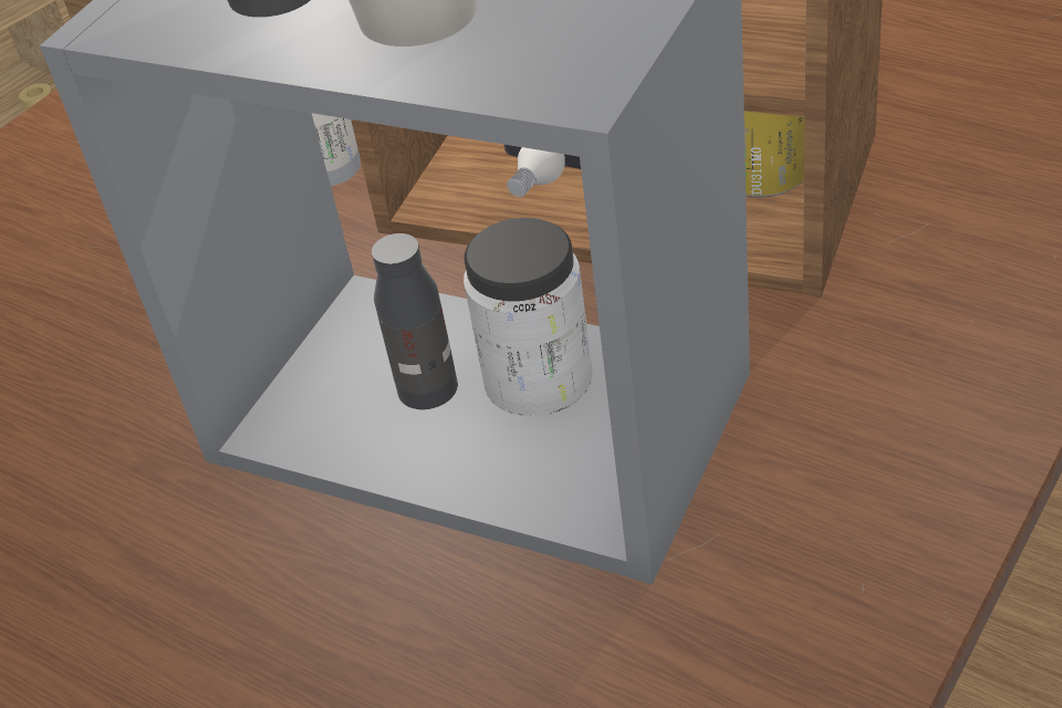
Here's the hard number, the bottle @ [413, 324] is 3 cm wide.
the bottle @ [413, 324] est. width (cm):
3
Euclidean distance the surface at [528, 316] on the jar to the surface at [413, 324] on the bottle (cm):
6
